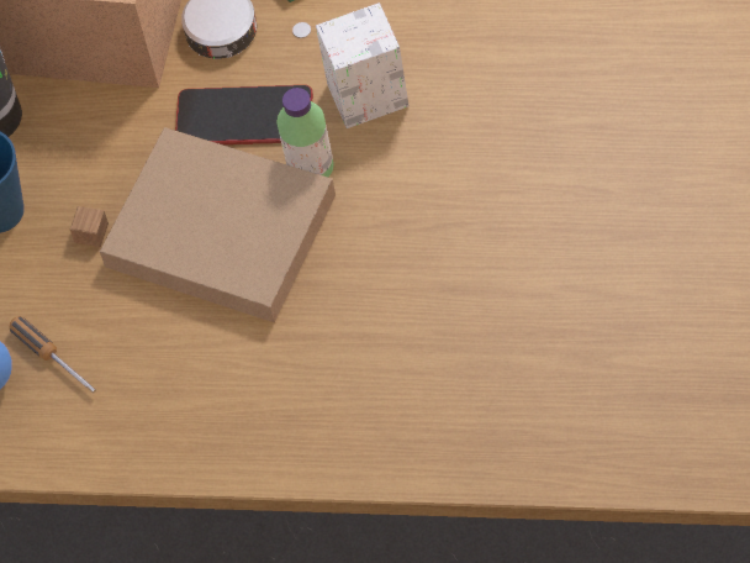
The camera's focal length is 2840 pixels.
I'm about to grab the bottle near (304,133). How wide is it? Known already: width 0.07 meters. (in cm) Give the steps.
True span = 7.0 cm (as stated)
So the width is 7.0 cm.
